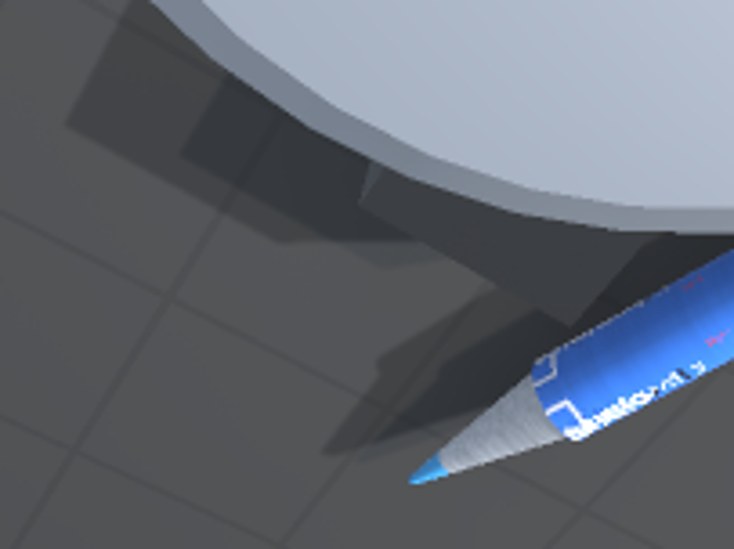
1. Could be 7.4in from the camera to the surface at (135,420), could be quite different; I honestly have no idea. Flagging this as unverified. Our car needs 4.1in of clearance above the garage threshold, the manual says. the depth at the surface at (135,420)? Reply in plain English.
Measured from the camera, the surface at (135,420) is 9.8in away.
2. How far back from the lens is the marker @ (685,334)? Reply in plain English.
In camera coordinates, the marker @ (685,334) has a depth of 8.1in.
